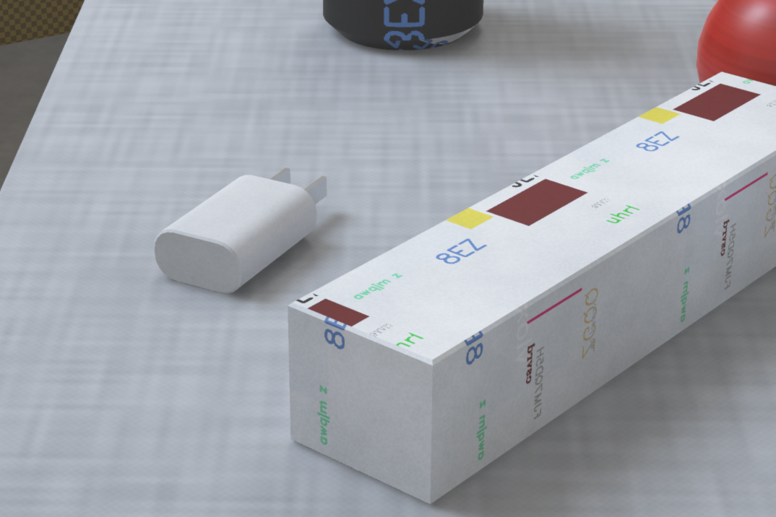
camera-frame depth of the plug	53 cm.
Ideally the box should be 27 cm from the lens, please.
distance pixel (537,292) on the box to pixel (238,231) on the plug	11 cm.
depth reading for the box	45 cm.
